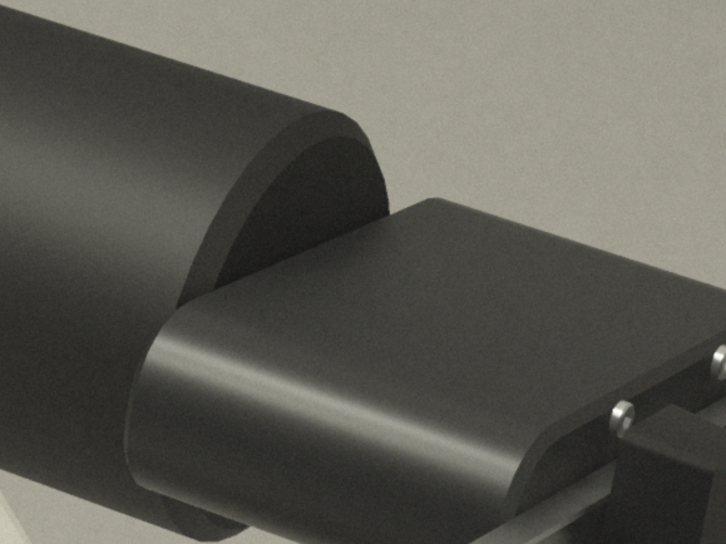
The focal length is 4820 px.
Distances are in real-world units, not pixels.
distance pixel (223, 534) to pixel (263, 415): 6 cm.
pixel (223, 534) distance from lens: 70 cm.
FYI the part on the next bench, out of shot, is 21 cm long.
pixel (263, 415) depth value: 64 cm.
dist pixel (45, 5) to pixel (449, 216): 138 cm.
